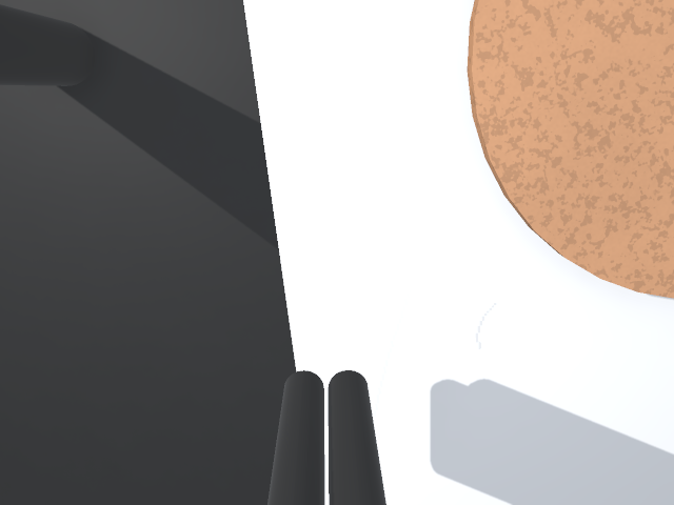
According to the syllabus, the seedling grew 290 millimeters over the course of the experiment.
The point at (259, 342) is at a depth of 1021 millimeters.
